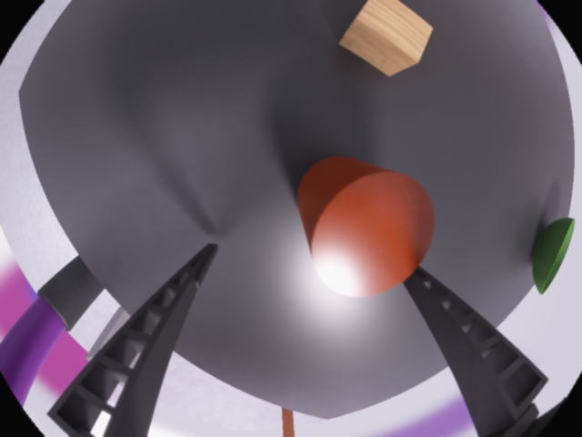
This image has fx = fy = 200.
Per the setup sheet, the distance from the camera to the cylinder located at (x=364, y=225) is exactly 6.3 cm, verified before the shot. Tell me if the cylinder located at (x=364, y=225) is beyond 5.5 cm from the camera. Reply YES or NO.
YES
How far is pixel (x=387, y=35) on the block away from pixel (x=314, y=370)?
about 29.3 cm
